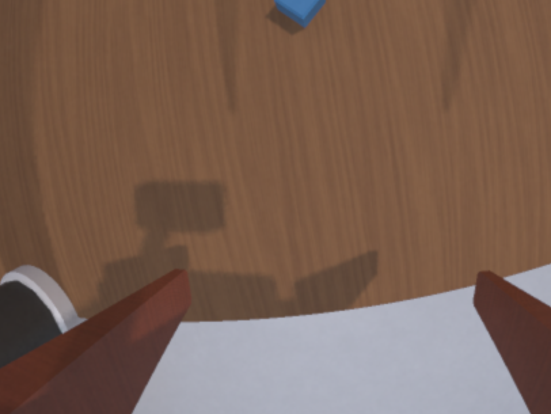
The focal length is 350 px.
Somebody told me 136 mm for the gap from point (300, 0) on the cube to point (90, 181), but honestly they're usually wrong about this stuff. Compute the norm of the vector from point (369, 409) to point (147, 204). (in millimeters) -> 1298 mm
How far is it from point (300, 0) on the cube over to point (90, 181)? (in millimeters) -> 176 mm
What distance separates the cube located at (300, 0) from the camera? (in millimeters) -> 152 mm
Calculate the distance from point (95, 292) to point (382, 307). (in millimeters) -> 958 mm
